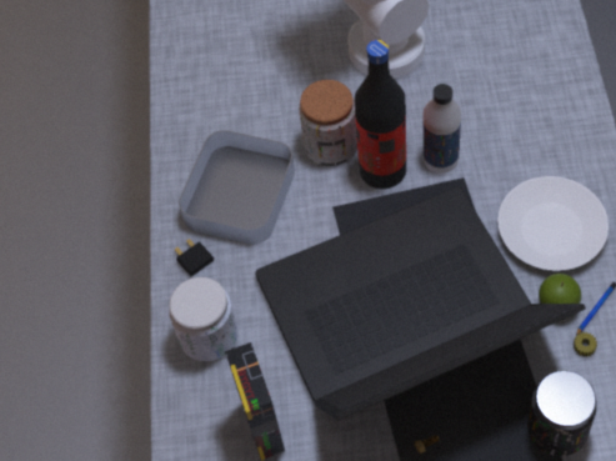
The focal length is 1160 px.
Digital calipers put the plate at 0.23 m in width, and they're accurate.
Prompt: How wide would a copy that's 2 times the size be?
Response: 0.46 m

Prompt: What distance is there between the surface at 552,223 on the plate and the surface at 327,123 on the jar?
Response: approximately 0.53 m

